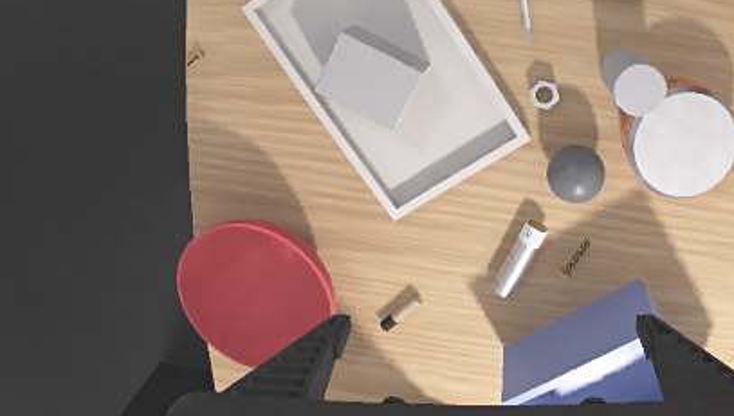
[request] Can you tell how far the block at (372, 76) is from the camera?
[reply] 39.9 cm
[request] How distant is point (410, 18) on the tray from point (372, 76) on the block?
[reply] 5.6 cm
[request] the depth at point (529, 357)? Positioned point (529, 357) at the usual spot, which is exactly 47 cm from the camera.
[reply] 47 cm
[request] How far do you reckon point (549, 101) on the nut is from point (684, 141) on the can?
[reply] 10.1 cm
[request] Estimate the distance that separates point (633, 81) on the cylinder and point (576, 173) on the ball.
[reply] 8 cm
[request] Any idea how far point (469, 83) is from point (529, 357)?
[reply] 22.6 cm
